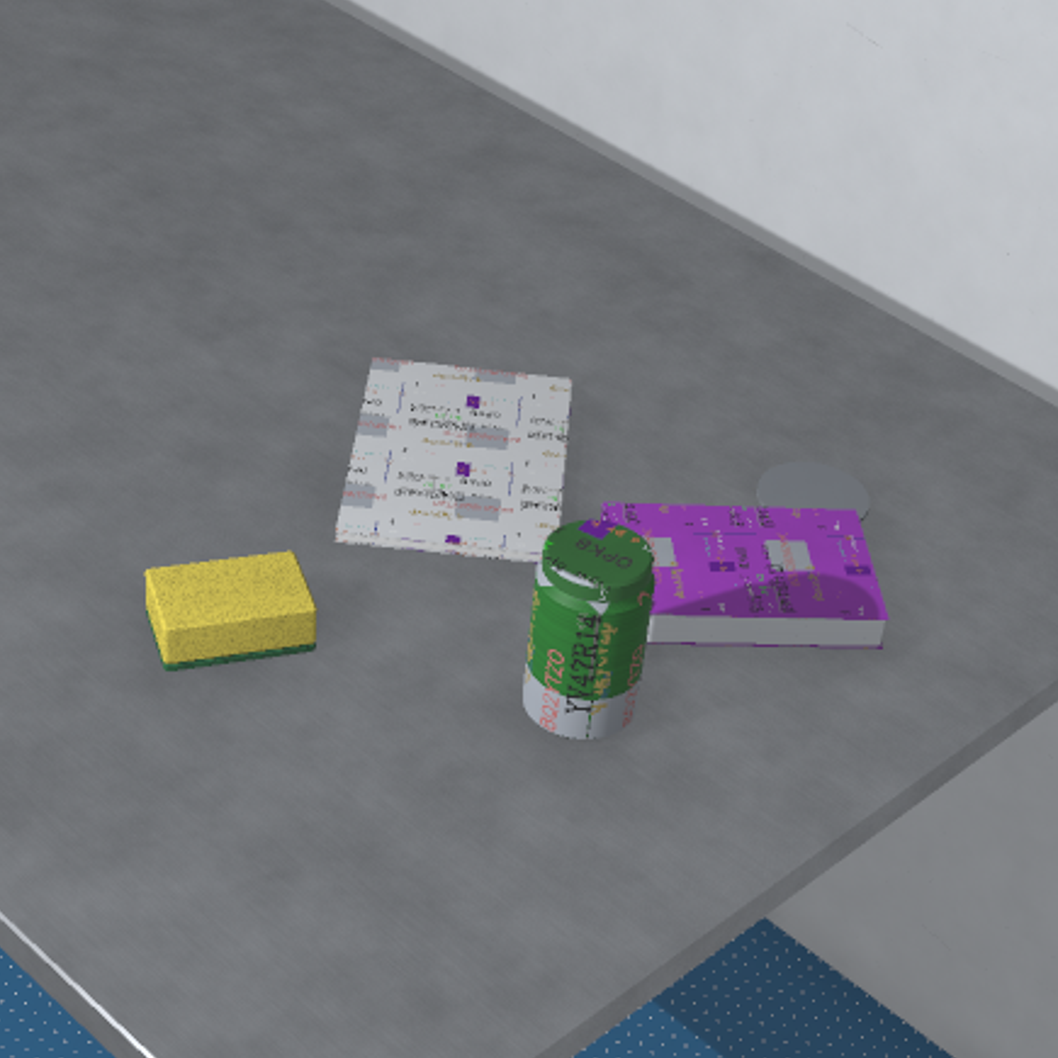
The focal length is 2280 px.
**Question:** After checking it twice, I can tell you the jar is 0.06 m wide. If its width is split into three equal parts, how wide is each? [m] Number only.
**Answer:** 0.02

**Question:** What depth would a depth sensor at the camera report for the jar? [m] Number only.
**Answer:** 1.18

